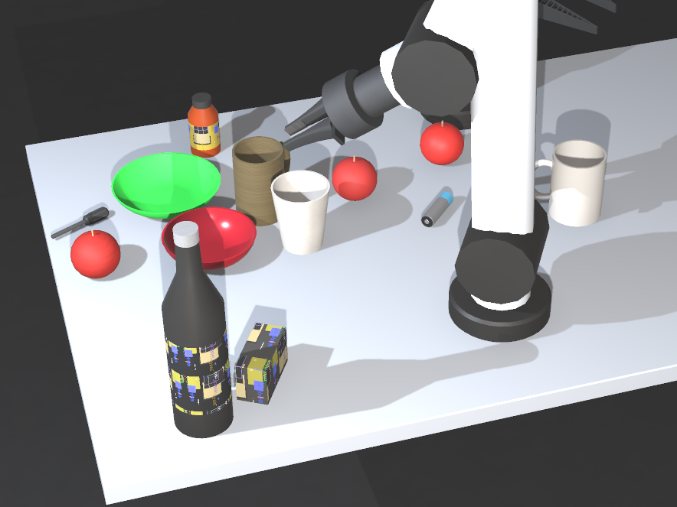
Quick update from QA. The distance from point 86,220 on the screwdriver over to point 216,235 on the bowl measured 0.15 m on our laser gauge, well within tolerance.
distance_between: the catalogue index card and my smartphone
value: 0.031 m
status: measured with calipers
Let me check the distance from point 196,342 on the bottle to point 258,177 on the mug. Approximately 0.35 m.
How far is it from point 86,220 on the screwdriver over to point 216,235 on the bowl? 0.15 m.
